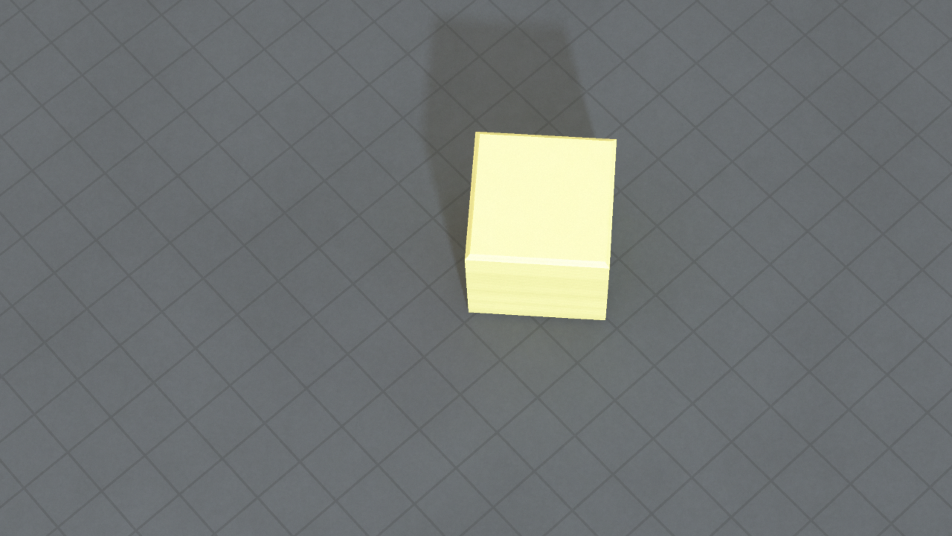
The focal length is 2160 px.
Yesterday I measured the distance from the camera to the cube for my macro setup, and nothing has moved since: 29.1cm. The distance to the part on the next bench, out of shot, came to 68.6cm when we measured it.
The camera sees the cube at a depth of 29.1cm.
